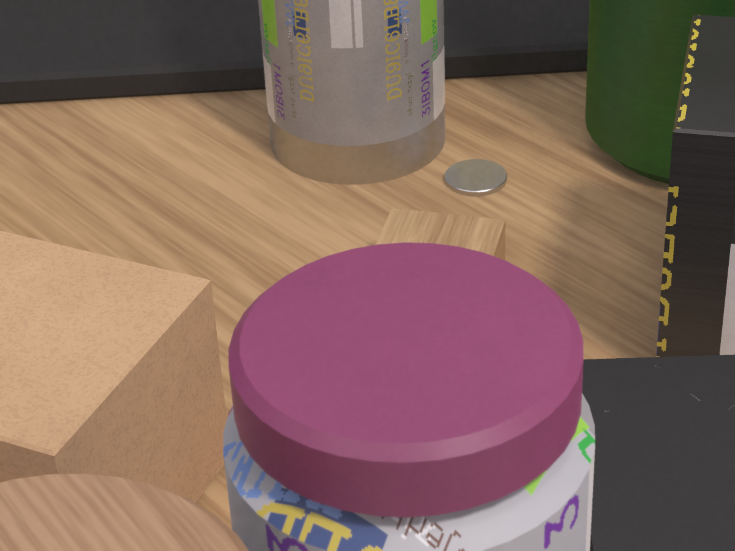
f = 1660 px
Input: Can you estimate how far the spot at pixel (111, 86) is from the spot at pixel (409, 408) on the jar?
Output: about 373 millimetres
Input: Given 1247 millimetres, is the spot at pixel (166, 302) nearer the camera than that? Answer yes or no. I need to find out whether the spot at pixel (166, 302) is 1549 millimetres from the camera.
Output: yes
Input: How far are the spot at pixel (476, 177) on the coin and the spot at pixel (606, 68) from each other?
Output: about 55 millimetres
